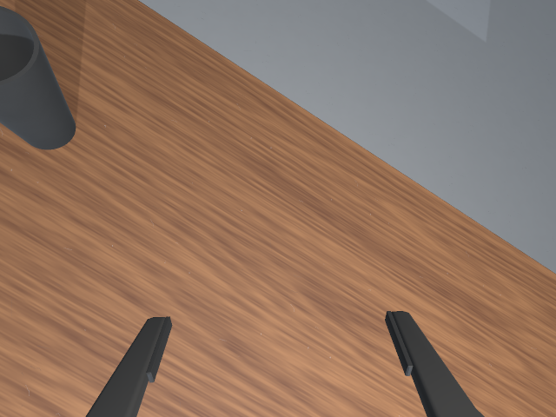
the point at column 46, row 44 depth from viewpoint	13.4 inches
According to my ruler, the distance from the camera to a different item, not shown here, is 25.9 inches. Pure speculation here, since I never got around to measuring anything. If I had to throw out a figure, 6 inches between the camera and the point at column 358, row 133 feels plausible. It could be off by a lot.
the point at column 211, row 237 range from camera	13 inches
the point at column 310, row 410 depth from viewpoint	12.2 inches
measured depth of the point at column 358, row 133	54.3 inches
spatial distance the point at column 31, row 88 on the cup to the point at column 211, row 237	7.2 inches
